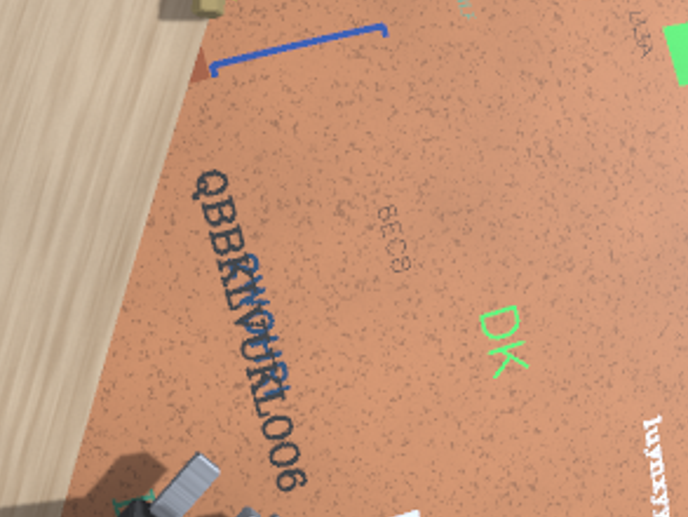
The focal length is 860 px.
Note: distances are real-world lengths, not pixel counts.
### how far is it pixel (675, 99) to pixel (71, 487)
17.6 cm

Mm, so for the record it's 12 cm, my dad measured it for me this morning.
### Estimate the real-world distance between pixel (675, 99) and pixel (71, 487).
12 cm

